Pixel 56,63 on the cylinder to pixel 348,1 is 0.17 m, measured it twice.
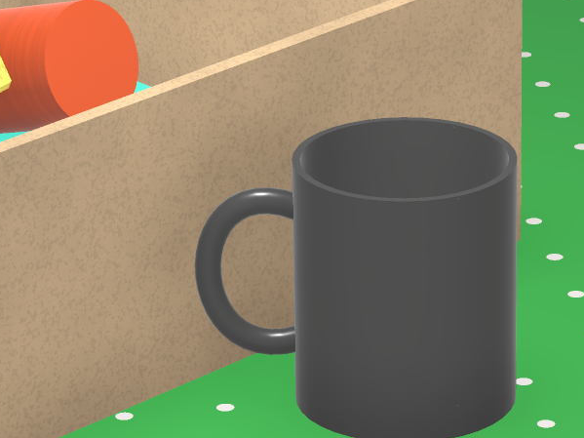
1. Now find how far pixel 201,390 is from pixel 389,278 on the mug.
0.11 m
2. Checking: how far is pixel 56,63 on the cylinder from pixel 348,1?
0.17 m
